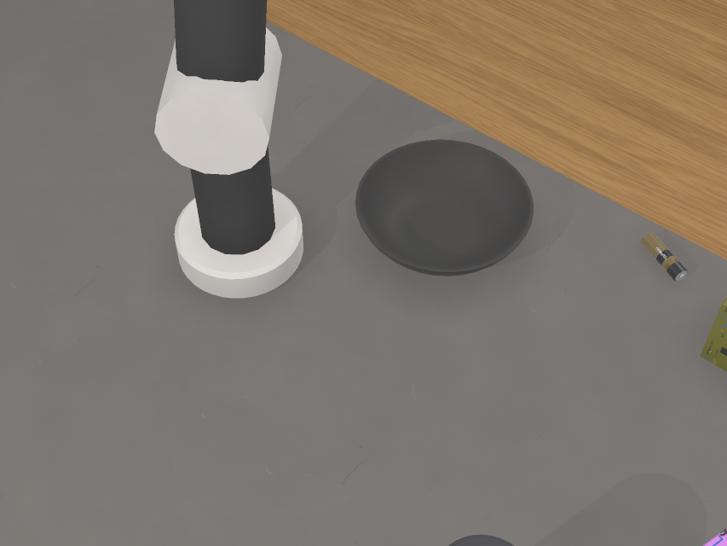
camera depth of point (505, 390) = 923 mm
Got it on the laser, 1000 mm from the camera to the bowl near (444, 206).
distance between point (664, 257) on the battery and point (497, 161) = 166 mm
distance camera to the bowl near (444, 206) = 1000 mm
